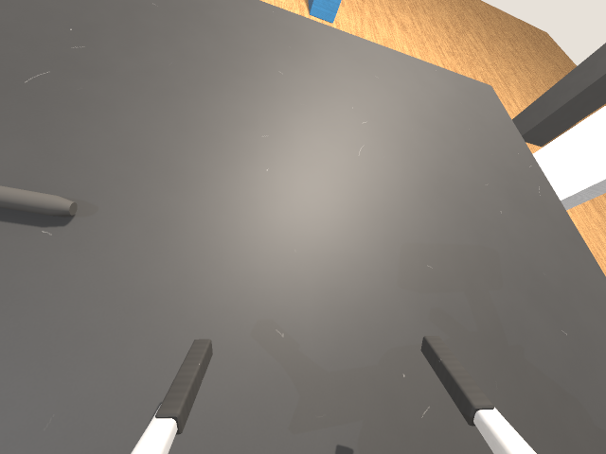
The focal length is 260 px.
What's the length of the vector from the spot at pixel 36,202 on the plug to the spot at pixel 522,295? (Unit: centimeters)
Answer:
30.1 centimeters
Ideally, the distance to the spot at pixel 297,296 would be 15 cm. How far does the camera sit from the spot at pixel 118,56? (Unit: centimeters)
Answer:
18.2 centimeters
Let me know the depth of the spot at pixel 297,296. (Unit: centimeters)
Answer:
14.3 centimeters
